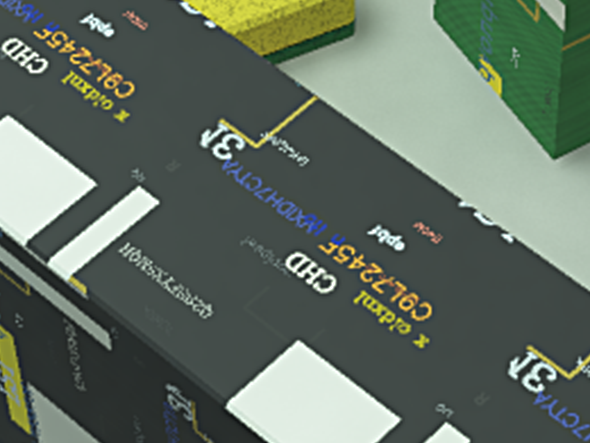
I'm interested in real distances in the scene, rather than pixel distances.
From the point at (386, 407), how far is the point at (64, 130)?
around 78 mm

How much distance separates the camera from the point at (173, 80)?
around 462 mm

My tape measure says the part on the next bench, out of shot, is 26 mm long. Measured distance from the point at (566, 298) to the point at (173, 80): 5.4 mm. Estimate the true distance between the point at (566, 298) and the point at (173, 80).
5.4 mm can't be right. It looks like about 80 mm.

